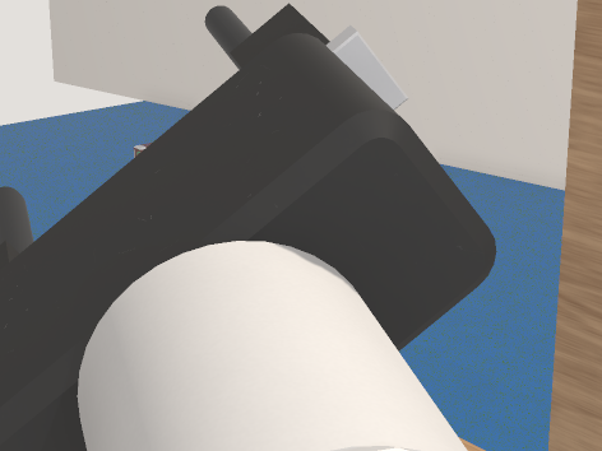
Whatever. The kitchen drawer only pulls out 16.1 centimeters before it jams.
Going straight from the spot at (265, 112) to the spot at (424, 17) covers 370 centimeters.
